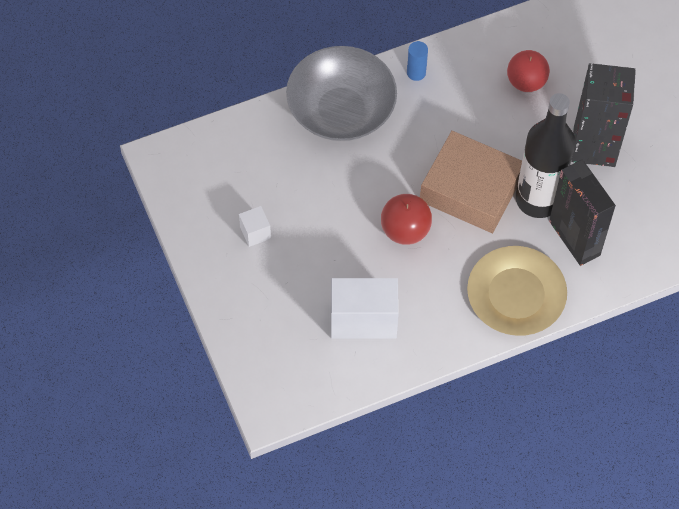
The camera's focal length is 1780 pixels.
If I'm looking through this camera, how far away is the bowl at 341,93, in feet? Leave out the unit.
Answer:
10
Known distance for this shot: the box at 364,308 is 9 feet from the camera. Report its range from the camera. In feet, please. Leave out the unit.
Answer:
9
